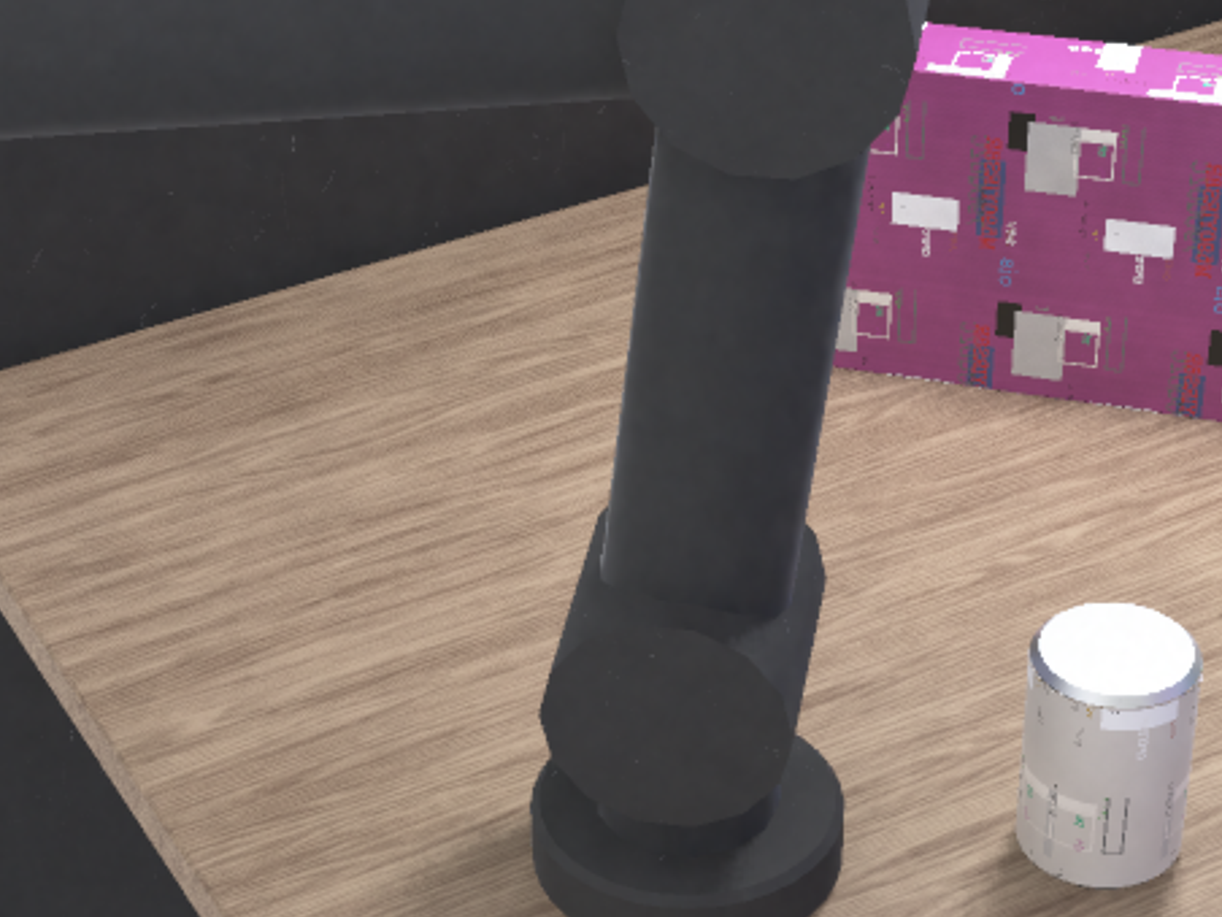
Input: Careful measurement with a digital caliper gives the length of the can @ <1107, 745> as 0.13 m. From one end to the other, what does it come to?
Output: 0.13 m
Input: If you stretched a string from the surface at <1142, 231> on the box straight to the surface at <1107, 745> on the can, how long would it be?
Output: 0.41 m
